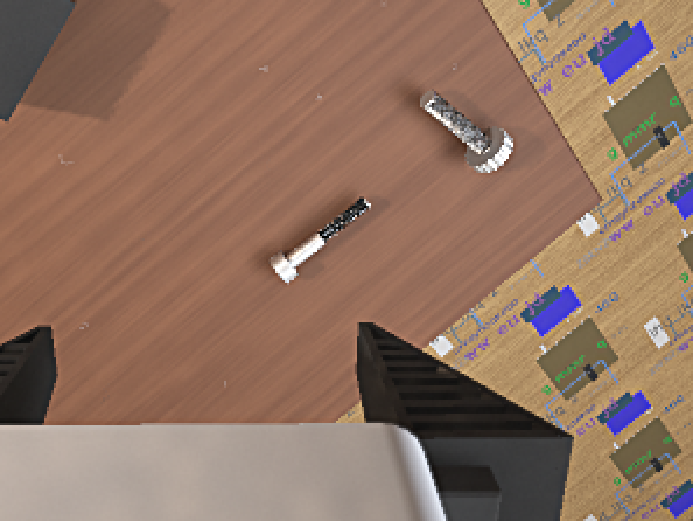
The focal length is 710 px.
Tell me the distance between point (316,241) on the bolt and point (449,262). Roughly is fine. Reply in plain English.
Looks like 3 inches.
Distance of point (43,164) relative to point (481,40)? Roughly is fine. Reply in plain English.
That's roughly 9 inches.
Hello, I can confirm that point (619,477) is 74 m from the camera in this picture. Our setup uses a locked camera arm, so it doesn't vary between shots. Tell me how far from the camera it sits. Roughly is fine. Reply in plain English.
I think there's been a mix-up: it looks like 74 inches, not 74 m.
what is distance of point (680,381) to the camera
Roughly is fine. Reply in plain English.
71 inches or so.
